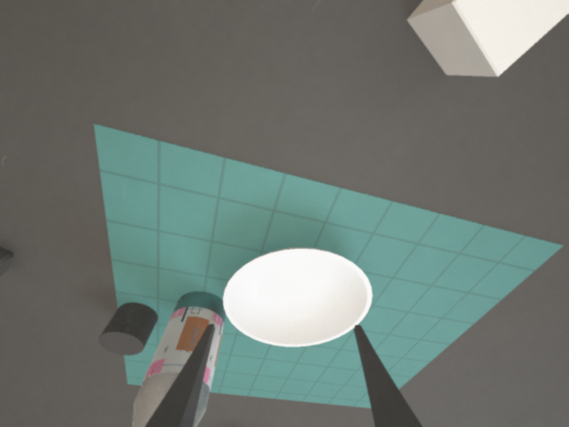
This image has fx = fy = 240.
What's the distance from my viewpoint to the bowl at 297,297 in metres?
0.196

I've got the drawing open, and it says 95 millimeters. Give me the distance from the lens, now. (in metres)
0.095

